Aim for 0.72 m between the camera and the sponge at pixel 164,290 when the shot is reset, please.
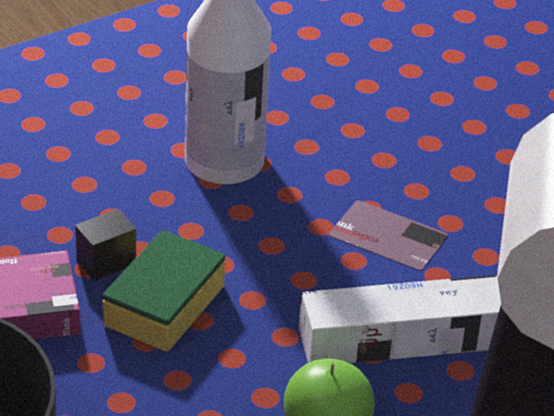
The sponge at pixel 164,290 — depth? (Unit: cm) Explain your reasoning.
Real span ≈ 6.7 cm
Opposite edges: (132, 262), (196, 317)
Apparent span = √((196 − 132)² + (317 − 262)²) = 84 px
Focal length ≈ 1870 px
Distance from the camera = focal length × real span / apparent span = 1870 × 6.7 / 84 = 149.2 cm
